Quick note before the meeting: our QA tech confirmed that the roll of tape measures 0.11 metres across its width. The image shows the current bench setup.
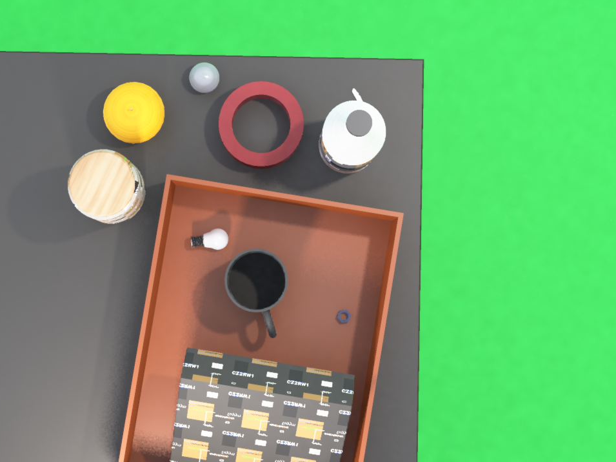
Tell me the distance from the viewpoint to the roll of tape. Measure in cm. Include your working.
Real span = 11.0 cm (from the question)
Opposite edges: (218, 125), (303, 125)
Span in pixels = 303 - 218 = 85 px
Focal length ~ 1720 px
Distance = focal length * real span / span in pixels = 1720 * 11.0 / 85 = 222.6 cm
